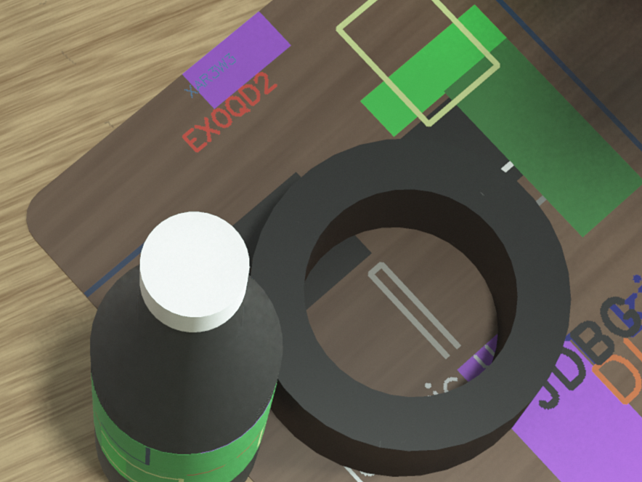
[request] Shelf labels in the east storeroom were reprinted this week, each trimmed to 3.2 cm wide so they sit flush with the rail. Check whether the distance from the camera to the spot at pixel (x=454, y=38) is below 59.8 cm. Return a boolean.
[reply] false
